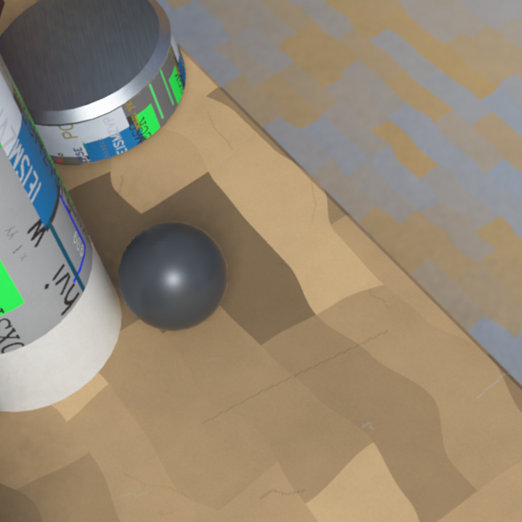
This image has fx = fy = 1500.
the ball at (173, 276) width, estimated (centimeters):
4.1
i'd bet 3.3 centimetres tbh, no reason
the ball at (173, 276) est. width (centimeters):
4.1
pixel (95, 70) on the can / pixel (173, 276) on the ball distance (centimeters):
12.5
